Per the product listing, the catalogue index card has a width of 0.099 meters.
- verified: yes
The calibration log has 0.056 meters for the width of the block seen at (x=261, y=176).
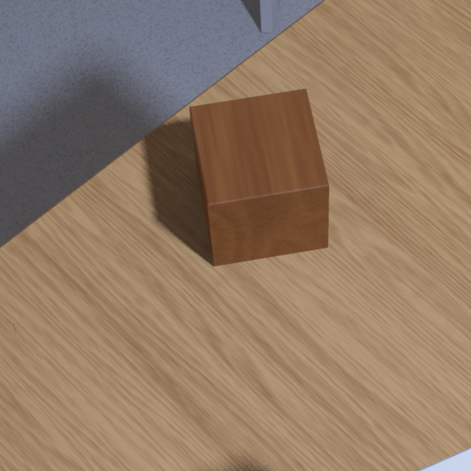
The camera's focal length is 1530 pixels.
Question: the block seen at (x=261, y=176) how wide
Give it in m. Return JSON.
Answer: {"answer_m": 0.056}

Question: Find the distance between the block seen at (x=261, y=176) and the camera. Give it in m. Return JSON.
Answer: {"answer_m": 0.675}

